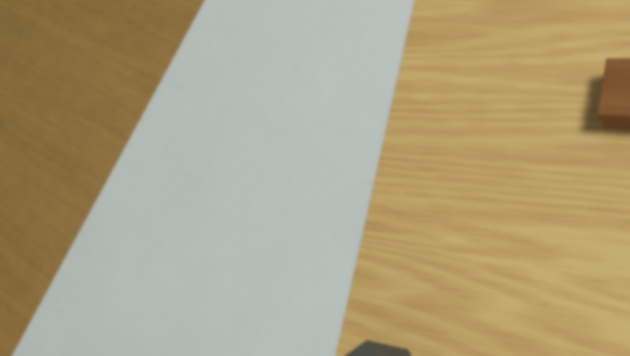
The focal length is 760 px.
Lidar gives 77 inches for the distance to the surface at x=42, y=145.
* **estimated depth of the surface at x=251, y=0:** 18.9 inches
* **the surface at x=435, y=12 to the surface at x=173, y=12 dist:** 60 inches
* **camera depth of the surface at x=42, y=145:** 77 inches
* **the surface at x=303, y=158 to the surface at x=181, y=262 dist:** 3.8 inches
